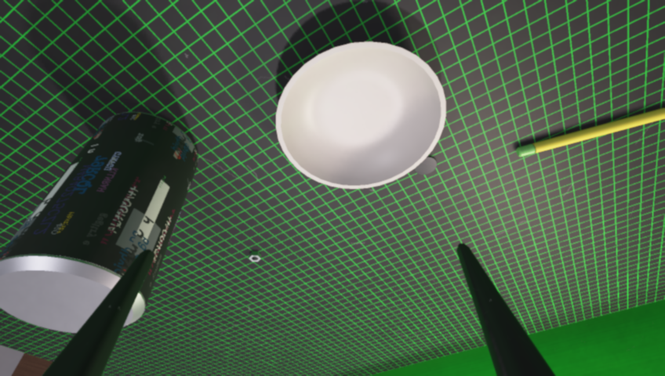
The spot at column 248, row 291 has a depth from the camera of 38.8cm.
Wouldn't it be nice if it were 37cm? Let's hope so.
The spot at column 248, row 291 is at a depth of 38.8cm.
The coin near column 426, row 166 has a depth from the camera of 27.4cm.
